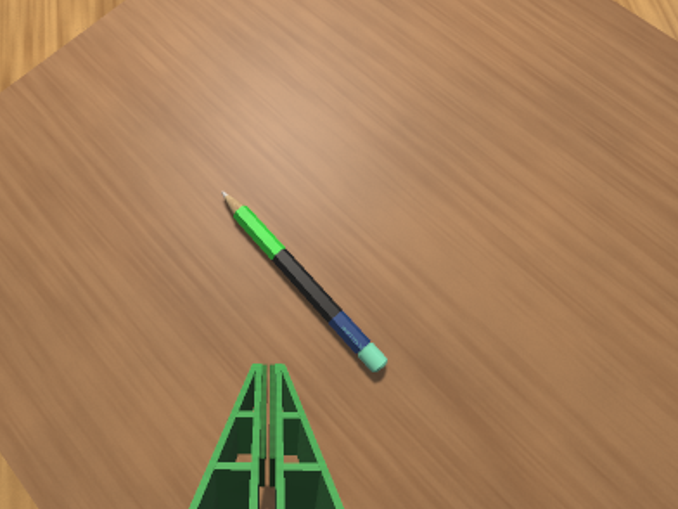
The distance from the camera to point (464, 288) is 19.1 cm.
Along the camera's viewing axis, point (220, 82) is 20.7 cm out.
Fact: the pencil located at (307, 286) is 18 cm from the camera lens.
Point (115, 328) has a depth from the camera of 17.2 cm.
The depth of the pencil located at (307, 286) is 18 cm.
